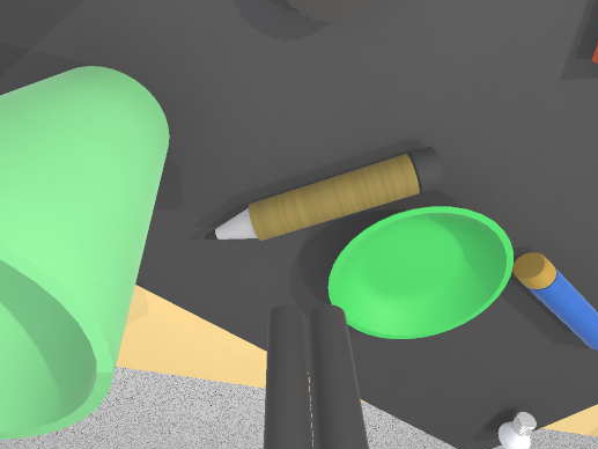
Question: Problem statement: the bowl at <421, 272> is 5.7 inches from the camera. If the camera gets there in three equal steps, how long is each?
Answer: 1.9 inches

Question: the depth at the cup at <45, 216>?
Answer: 1.9 inches

